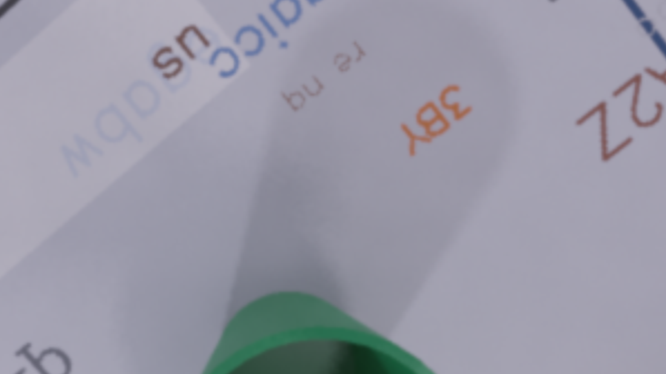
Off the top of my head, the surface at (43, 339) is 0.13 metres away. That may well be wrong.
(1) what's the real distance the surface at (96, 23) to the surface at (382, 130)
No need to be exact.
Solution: 0.1 metres.
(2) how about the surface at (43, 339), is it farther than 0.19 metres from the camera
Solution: Yep.
